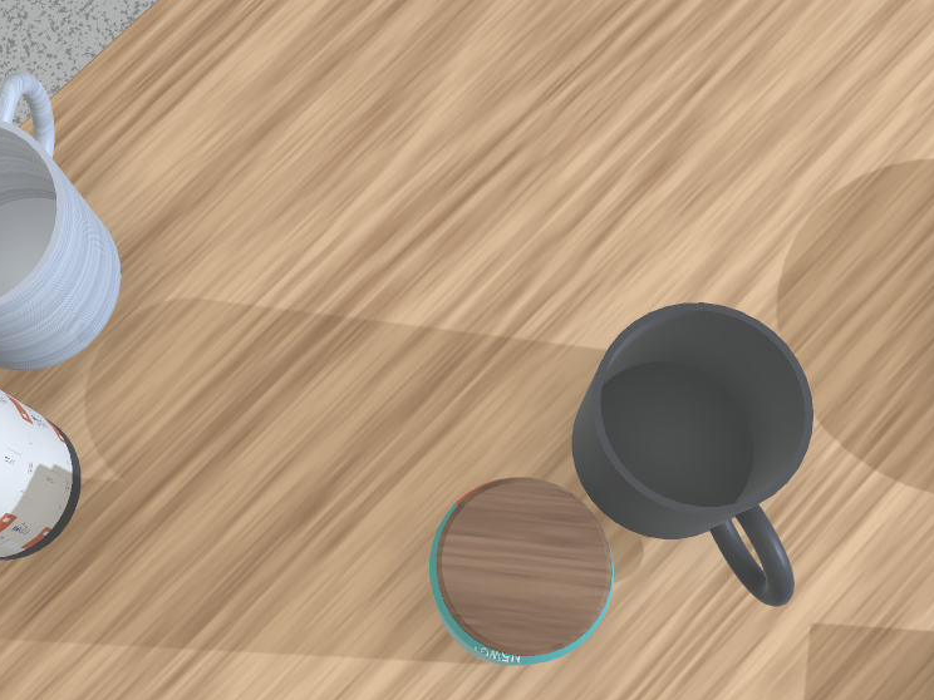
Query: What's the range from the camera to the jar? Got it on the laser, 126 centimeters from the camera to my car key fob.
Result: 43.6 centimeters
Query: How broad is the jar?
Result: 6 centimeters
